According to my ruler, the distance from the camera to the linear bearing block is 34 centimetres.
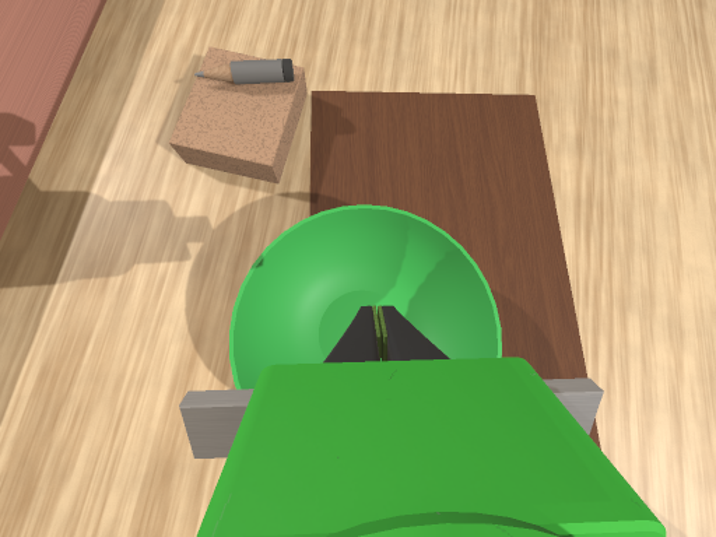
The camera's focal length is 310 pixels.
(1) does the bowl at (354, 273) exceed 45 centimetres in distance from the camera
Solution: No
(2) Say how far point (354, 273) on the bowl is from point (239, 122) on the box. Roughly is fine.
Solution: ~18 centimetres
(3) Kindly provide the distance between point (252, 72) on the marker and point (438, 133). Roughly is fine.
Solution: ~20 centimetres
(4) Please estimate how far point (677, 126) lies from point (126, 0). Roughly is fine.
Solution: ~65 centimetres
